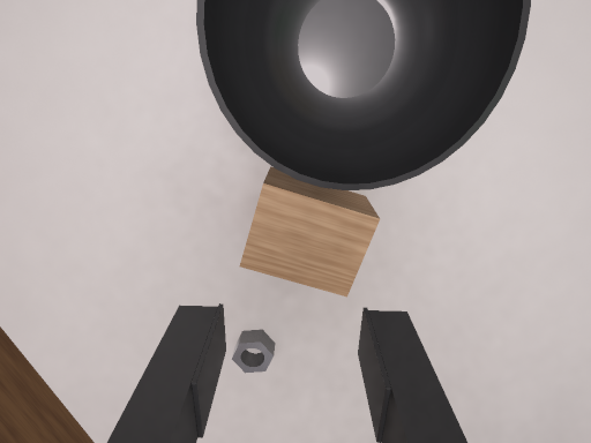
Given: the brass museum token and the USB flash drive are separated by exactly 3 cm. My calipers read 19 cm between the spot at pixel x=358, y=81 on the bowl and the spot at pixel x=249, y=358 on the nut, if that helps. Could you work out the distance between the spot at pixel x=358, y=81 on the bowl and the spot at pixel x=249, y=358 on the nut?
19 cm
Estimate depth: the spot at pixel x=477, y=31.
approximately 15 cm
